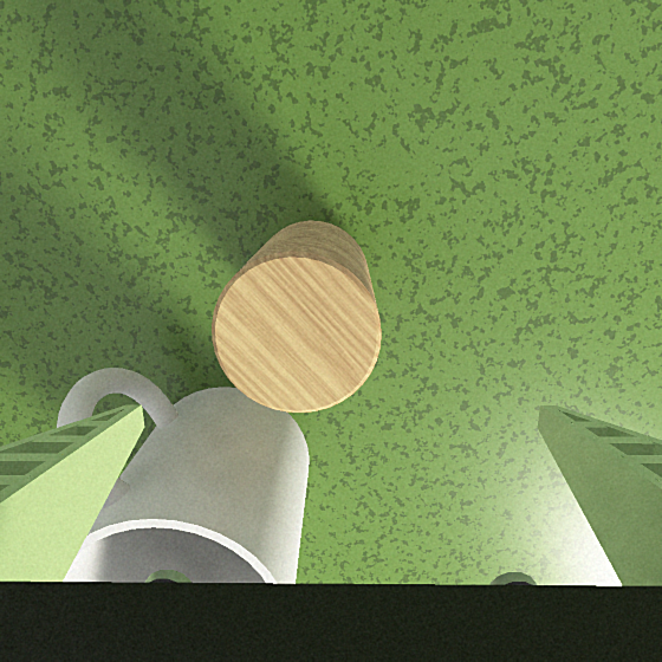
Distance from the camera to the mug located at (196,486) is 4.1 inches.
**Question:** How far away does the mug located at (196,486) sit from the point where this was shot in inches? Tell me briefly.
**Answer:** The camera sees the mug located at (196,486) at a depth of 4.1 inches.

